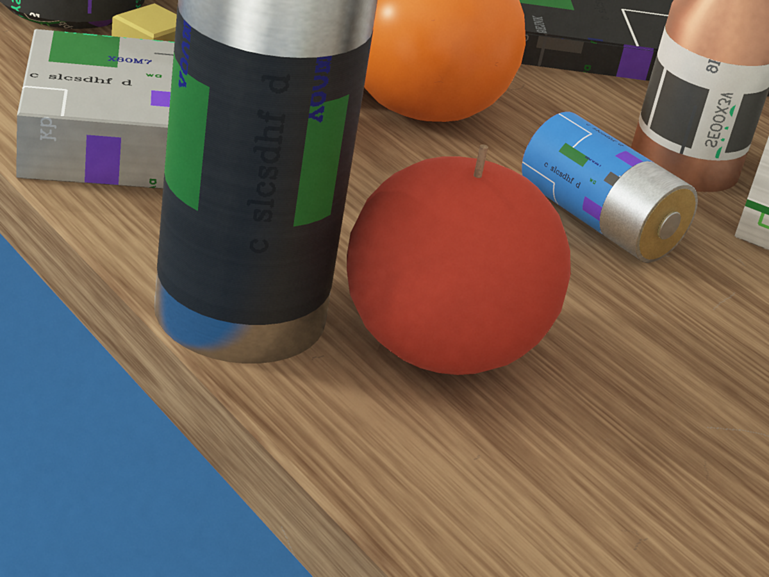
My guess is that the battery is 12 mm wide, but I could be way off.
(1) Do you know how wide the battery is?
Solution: Approximately 32 mm.
